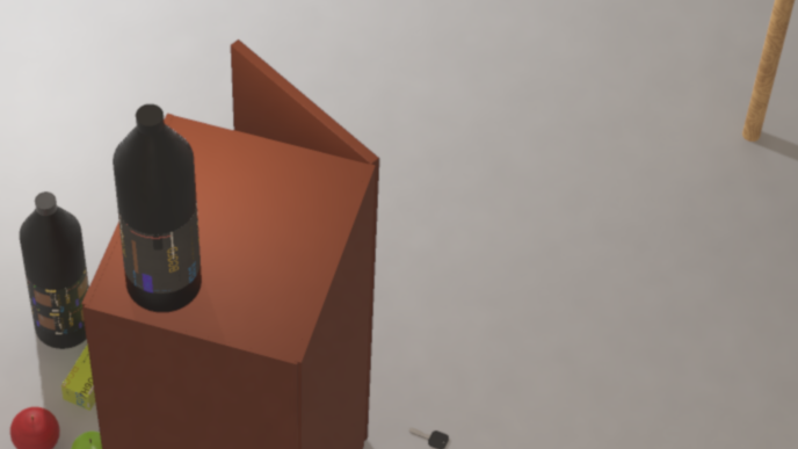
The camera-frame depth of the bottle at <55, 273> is 3.3 m.
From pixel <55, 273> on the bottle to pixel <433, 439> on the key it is 0.6 m.
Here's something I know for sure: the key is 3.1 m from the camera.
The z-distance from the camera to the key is 3.1 m.
